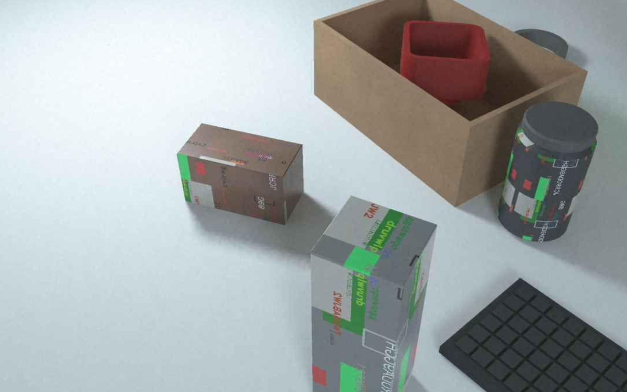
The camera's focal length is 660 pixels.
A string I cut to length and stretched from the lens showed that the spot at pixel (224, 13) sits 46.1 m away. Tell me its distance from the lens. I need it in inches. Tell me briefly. It looks closer to 46.1in, so I'd double-check that 46.1 m.
